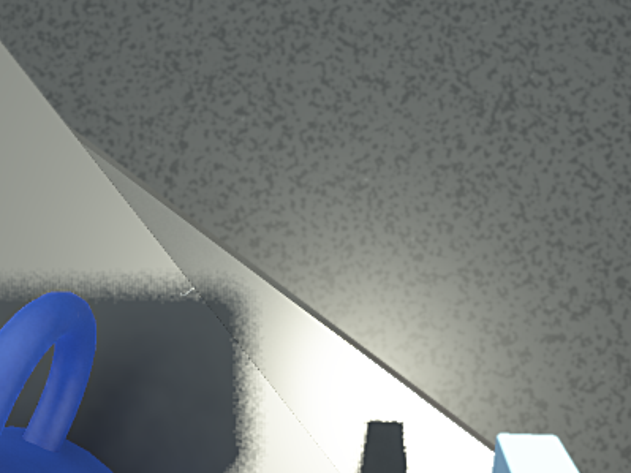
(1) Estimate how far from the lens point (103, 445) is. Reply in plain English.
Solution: The depth of point (103, 445) is 21.3 centimetres.
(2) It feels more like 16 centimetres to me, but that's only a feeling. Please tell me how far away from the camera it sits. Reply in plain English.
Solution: The depth of point (103, 445) is 21.3 centimetres.
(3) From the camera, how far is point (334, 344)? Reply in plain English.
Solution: Relative to the camera, point (334, 344) sits at a depth of 22.1 centimetres.
